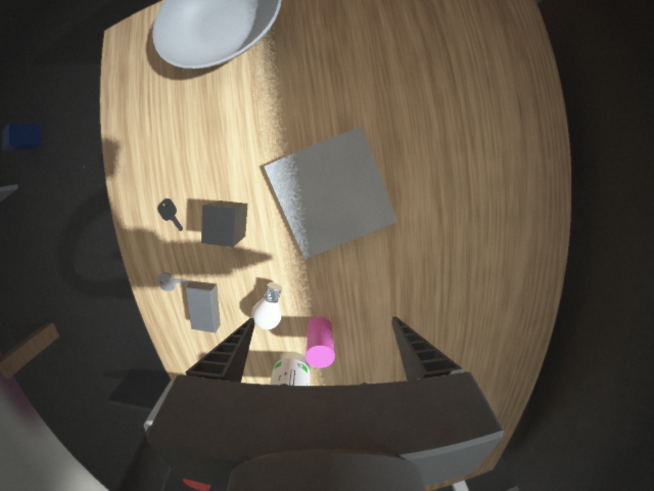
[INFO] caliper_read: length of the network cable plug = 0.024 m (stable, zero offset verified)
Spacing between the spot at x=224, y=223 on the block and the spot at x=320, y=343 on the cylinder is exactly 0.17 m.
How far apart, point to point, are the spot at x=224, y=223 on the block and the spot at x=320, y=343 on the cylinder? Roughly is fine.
0.17 m

